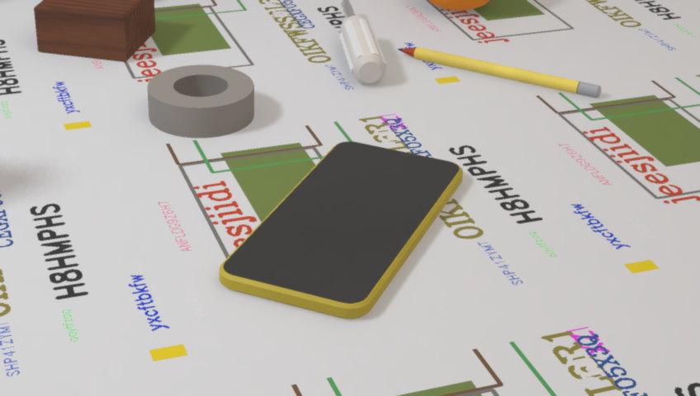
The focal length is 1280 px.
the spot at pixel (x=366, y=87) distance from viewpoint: 31.3 inches
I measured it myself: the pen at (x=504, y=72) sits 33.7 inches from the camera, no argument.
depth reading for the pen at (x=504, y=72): 33.7 inches
